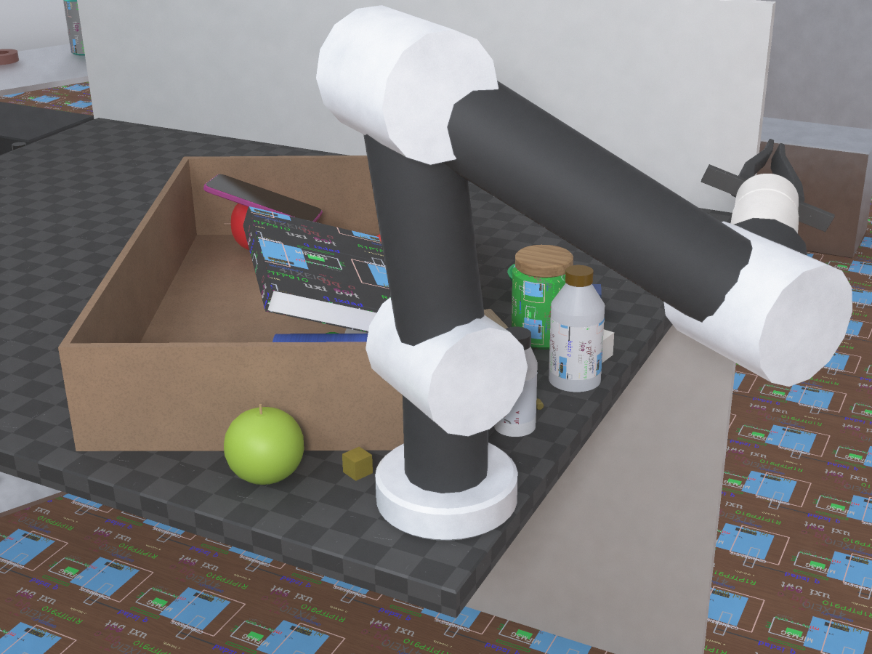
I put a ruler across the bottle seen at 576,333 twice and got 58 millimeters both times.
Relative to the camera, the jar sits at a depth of 1386 millimeters.
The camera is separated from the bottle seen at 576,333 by 1300 millimeters.
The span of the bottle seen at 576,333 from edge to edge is 58 millimeters.
